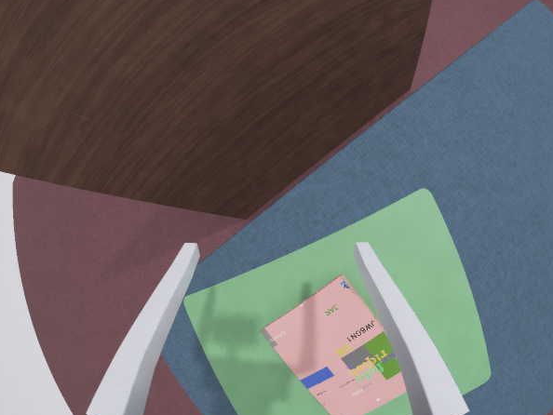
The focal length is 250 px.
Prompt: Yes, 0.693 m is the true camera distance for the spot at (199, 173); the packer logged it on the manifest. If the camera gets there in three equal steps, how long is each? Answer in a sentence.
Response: It works out to 0.231 m.

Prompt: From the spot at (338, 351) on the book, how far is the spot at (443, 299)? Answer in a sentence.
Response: From the spot at (338, 351) on the book to the spot at (443, 299) it is 0.141 m.

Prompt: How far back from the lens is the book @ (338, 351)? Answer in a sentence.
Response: Measured from the camera, the book @ (338, 351) is 0.253 m away.

